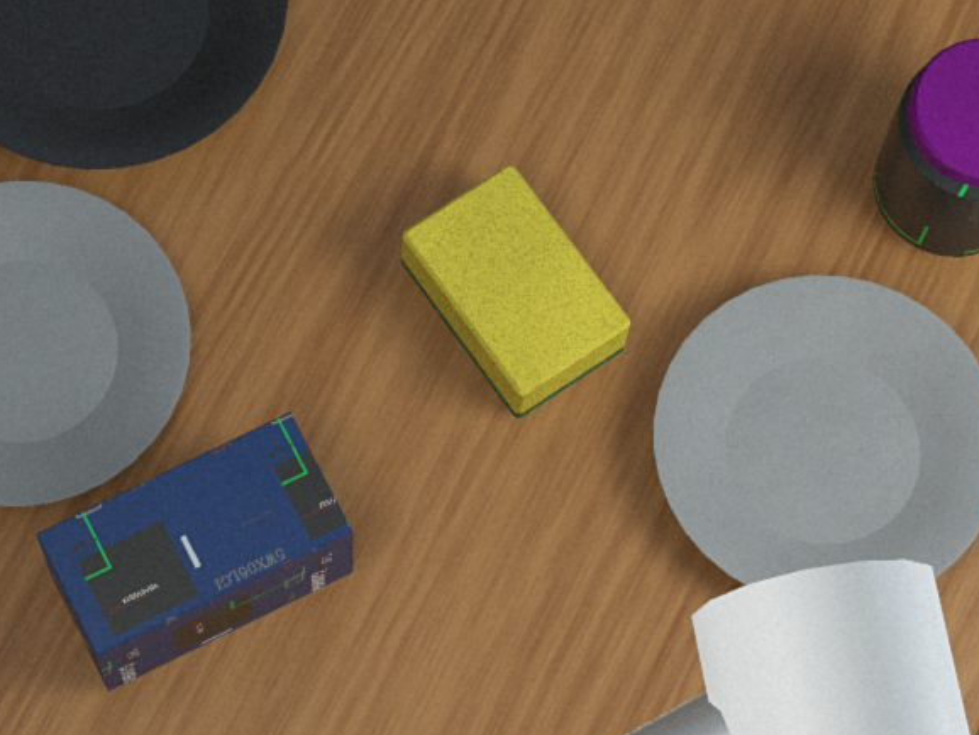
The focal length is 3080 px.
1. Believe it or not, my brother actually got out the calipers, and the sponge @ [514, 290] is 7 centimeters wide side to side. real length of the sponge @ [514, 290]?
~10 centimeters
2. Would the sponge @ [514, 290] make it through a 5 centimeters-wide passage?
No
